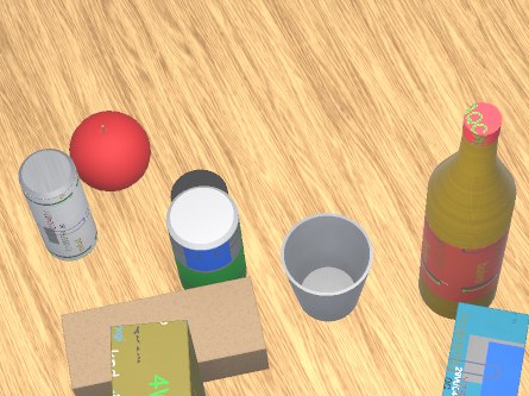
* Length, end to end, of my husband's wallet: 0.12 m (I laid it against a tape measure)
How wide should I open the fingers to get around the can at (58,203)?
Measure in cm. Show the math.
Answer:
Depth: about 134.6 cm
Edge pixels: (32, 214), (85, 195)
Apparent size = sqrt((85 - 32)^2 + (214 - 195)^2) = 56 px
Focal length: about 1450 px
Real size = depth * apparent size / focal length = 134.6 * 56 / 1450 = 5.2 cm
